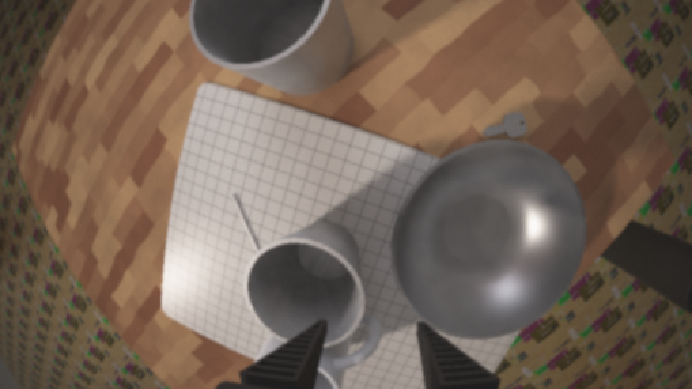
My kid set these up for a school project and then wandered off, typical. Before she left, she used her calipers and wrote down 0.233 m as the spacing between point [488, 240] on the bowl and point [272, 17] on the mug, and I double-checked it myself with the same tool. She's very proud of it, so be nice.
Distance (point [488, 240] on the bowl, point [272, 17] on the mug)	0.233 m
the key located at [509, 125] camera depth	0.206 m
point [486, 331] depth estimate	0.189 m
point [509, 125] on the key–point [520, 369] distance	0.929 m
